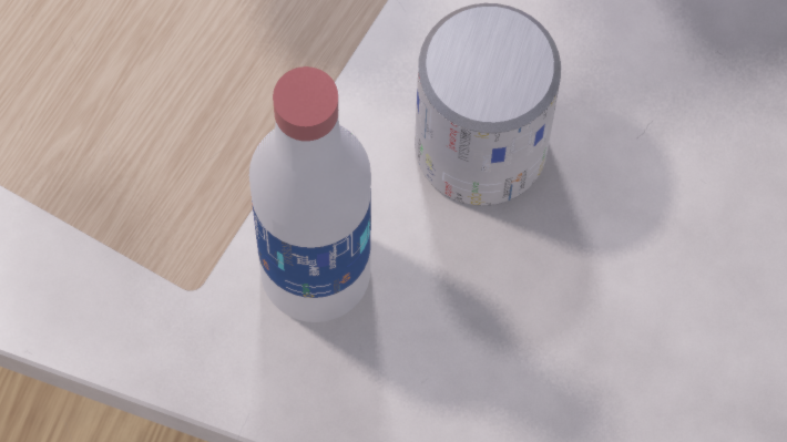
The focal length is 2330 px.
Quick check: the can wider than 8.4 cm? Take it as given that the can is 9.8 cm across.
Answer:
Yes
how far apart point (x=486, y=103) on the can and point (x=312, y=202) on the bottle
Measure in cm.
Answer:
17.1 cm
